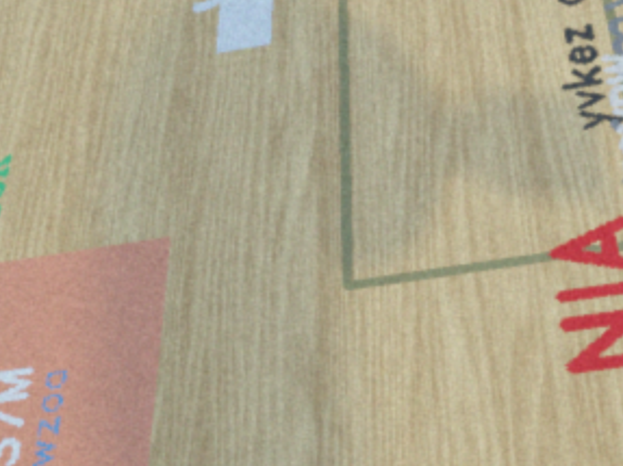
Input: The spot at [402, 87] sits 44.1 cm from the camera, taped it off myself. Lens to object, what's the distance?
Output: 44.1 cm.
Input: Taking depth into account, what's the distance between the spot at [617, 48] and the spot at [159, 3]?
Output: 23.4 cm.
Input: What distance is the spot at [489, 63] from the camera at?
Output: 43.5 cm.
